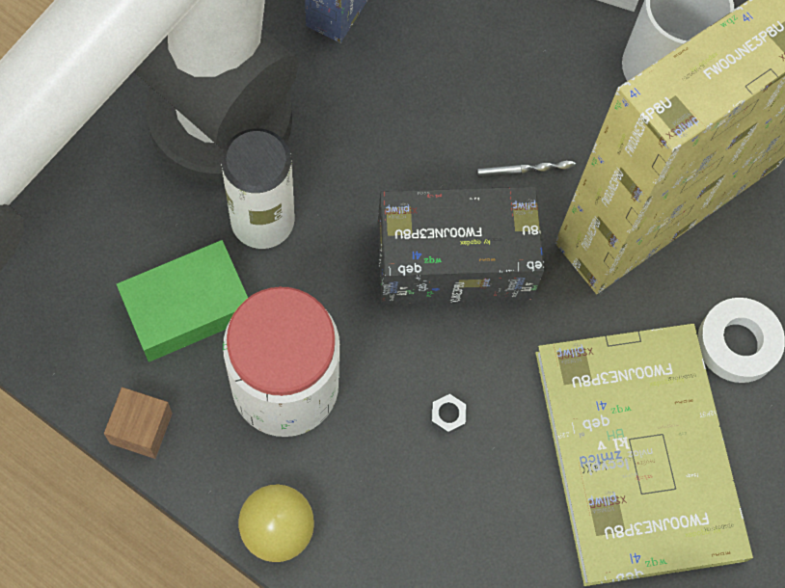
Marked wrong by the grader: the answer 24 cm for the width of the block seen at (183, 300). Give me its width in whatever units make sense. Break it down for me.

Distance ~ 121.5 cm
Endpoints: (132, 323), (238, 279)
Size in the image = sqrt((238 - 132)**2 + (323 - 279)**2) = 115 px
Focal length ~ 1530 px
Real size = distance * size in the image / focal length = 121.5 * 115 / 1530 = 9.1 cm
